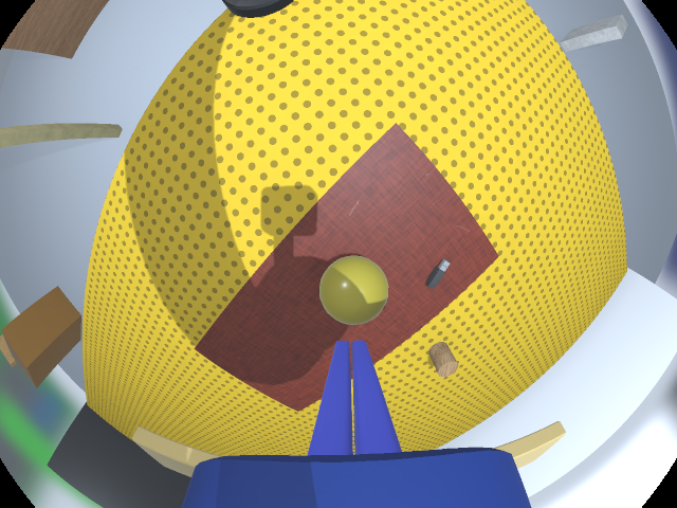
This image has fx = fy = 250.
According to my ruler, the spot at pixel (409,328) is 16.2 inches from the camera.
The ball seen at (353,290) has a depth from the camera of 11 inches.
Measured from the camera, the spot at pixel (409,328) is 16.2 inches away.
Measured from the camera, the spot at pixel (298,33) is 9.4 inches away.
